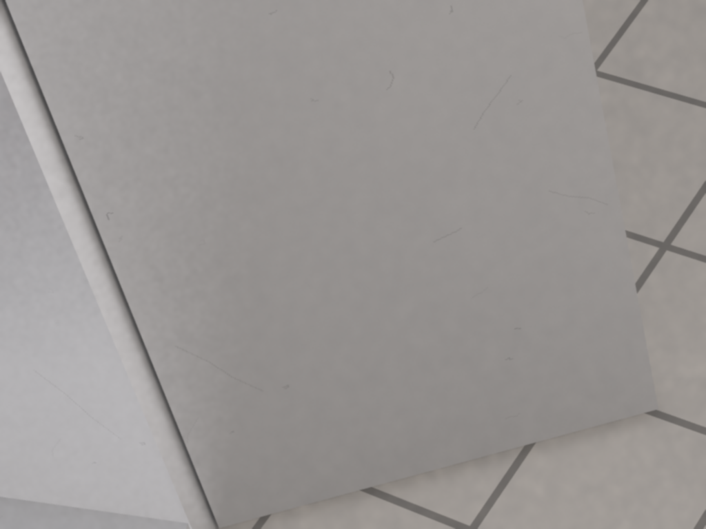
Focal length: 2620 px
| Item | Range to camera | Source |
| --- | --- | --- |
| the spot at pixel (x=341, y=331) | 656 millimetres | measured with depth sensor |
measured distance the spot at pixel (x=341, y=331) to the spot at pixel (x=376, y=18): 102 millimetres
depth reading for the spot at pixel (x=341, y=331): 656 millimetres
